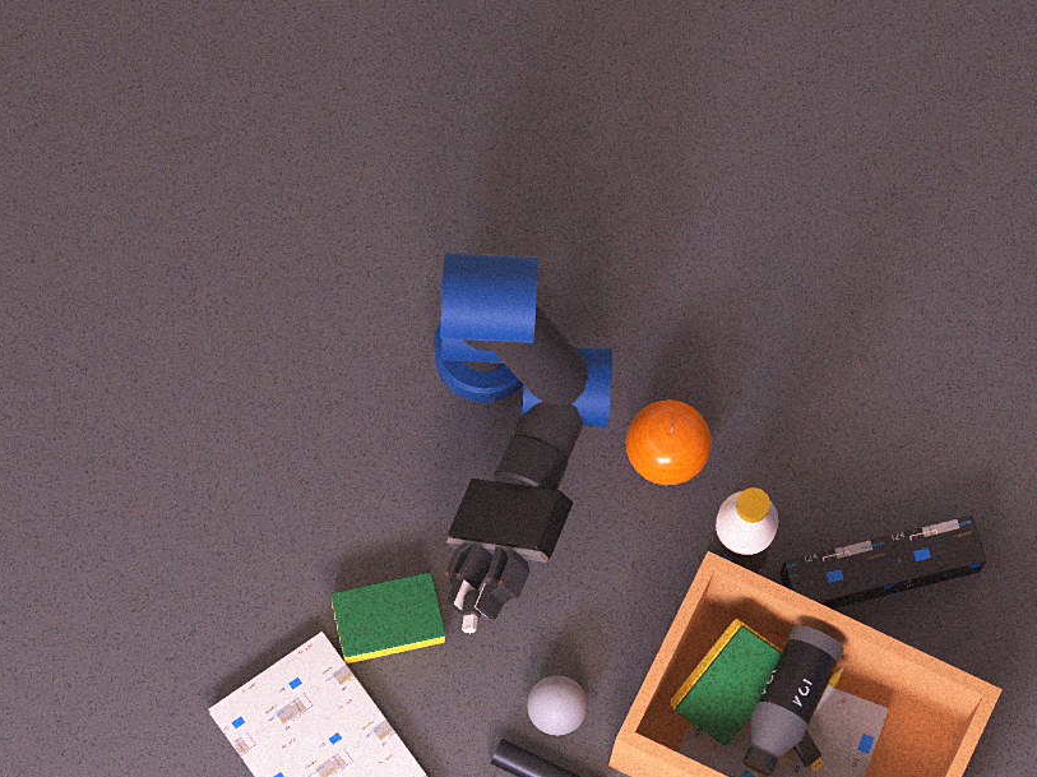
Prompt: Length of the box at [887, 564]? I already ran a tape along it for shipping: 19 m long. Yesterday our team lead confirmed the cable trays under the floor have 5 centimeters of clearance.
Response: 19 m can't be right. It looks like about 19 centimeters.

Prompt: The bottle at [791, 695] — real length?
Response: 14 centimeters

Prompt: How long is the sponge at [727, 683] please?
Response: 10 centimeters

